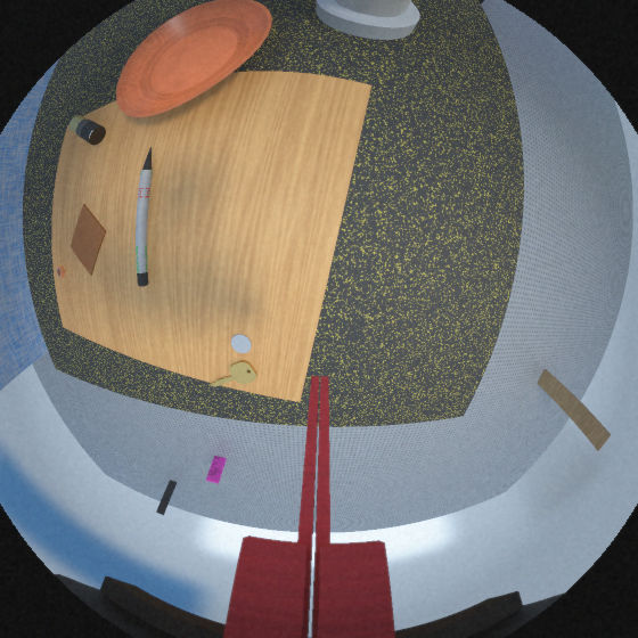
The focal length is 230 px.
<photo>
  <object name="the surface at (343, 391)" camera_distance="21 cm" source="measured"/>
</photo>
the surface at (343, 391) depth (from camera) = 21 cm.
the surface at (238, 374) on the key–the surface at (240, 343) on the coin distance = 3.2 cm.
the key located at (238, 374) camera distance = 19.7 cm.
